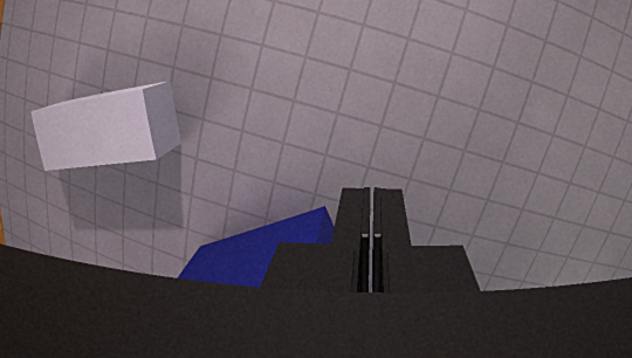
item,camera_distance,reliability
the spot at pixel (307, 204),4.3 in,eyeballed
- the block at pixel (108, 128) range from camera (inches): 6.6
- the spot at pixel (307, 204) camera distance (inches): 7.8
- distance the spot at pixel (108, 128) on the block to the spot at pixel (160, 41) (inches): 1.9
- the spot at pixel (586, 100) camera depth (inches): 6.4
